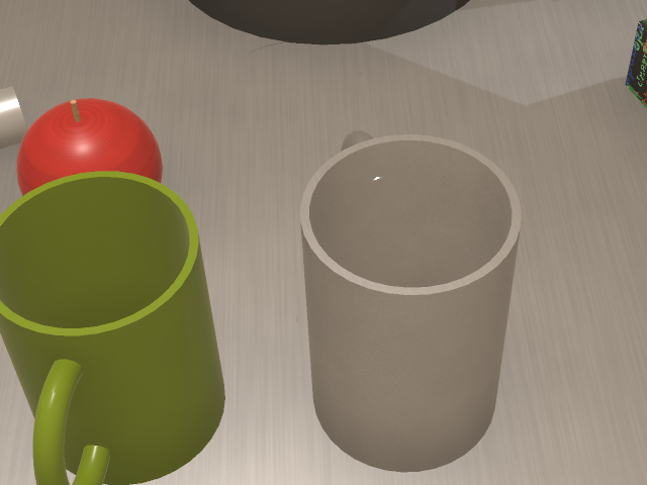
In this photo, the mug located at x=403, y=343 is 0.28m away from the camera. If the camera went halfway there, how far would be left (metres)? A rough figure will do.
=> 0.14m
